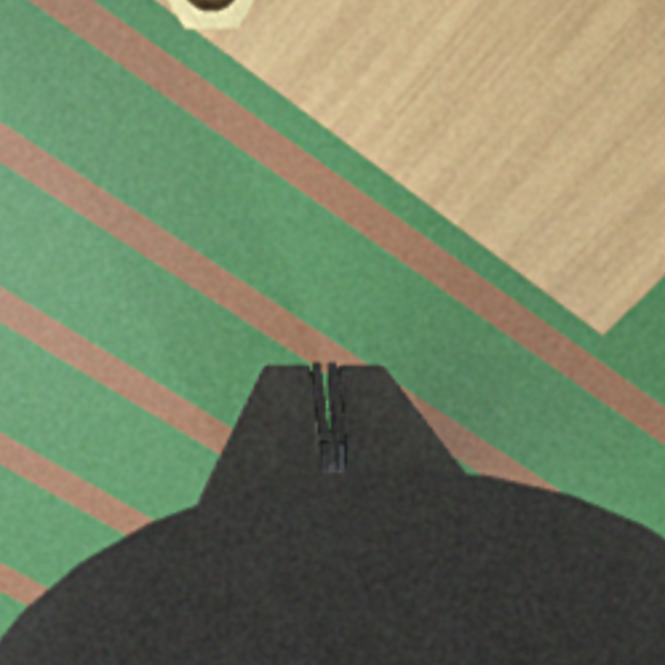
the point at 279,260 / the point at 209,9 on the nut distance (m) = 0.109
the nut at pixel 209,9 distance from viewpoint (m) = 0.392
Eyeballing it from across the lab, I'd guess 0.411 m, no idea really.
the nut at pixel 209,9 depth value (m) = 0.392
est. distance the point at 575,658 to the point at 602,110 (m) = 0.399
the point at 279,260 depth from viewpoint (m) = 0.458
